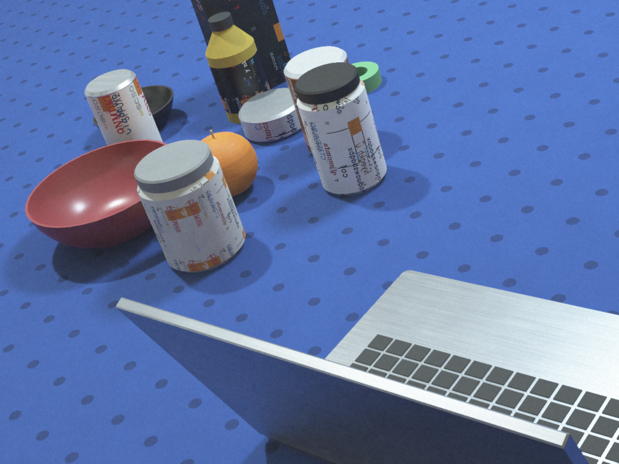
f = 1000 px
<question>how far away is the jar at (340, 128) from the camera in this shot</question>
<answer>102.5 cm</answer>
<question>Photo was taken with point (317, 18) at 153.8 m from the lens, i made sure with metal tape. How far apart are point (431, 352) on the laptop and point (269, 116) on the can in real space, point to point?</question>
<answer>48.8 cm</answer>
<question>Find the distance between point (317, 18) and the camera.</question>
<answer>About 153.8 cm, going by the photo. Is 153.8 m a typo?</answer>
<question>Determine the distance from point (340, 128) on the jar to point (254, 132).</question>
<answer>22.5 cm</answer>
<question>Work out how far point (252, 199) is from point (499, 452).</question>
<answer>65.1 cm</answer>
